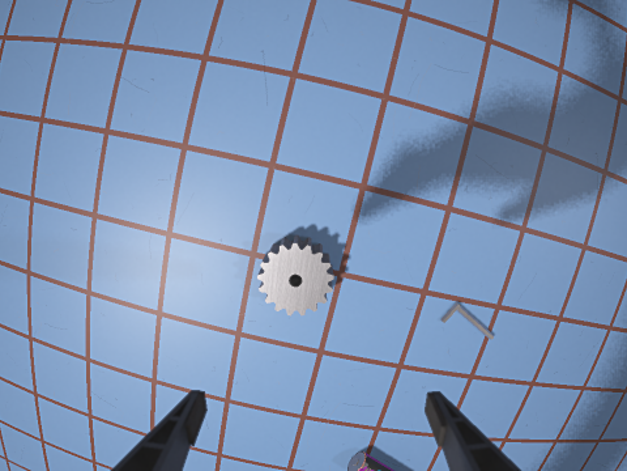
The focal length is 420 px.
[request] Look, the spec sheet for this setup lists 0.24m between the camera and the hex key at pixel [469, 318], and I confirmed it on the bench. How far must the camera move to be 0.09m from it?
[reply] 0.15m
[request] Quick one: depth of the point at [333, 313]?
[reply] 0.24m
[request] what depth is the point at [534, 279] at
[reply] 0.24m
